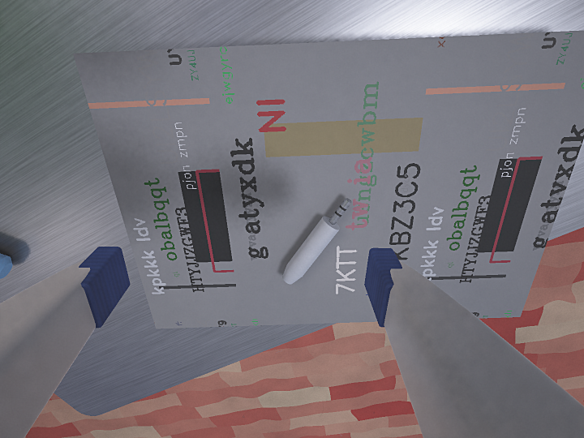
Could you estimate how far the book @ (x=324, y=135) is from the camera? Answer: 0.139 m
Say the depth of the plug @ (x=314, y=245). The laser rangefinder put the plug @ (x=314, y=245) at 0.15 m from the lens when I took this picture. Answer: 0.15 m
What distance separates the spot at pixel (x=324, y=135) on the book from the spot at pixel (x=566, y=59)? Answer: 0.096 m
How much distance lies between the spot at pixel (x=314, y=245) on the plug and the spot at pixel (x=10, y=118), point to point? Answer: 0.162 m
